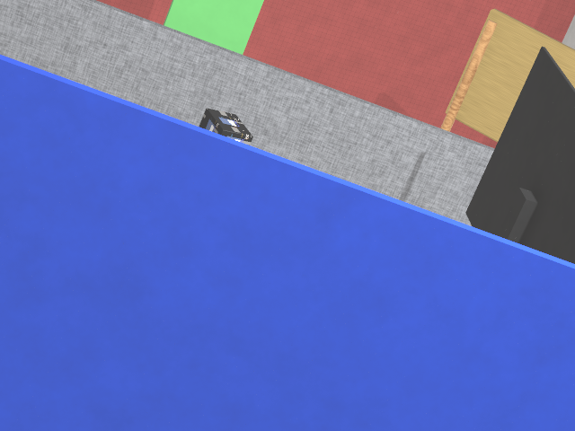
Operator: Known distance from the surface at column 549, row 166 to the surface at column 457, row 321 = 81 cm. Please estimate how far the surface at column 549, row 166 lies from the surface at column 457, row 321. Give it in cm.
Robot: 81 cm.
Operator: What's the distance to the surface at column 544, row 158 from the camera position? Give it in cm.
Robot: ~406 cm.
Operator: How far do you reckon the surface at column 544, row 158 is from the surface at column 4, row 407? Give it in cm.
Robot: ~137 cm.
